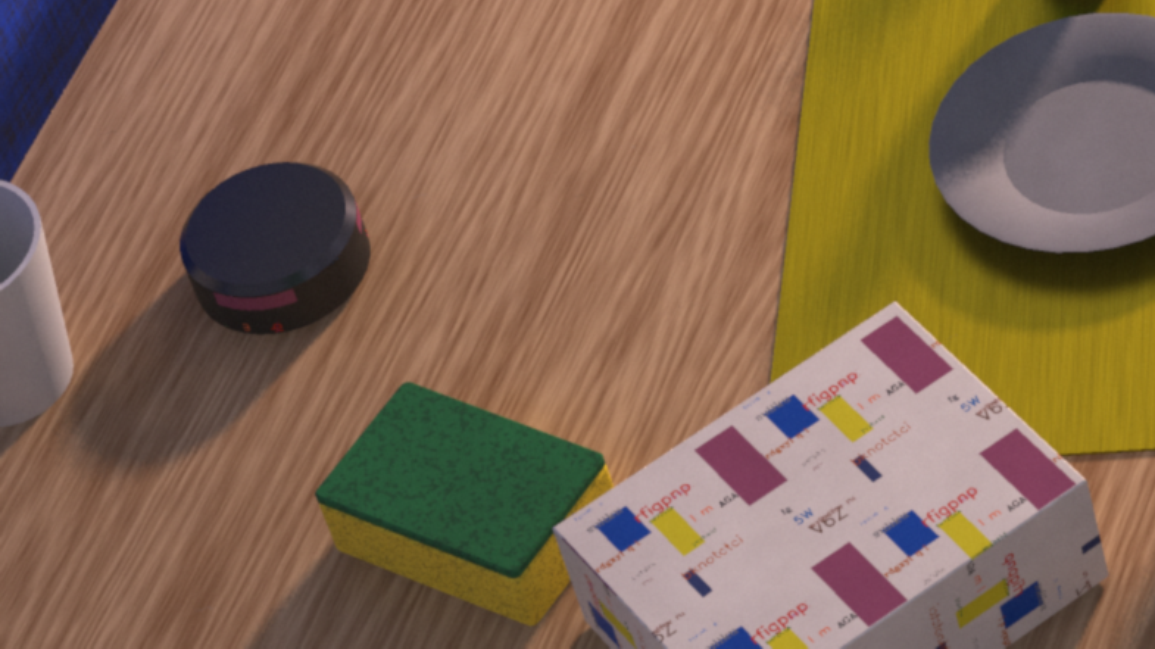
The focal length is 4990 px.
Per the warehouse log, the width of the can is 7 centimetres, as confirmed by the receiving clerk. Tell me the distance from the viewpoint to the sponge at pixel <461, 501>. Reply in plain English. That's 184 centimetres.
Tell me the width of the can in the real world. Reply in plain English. You said it's 7 centimetres.
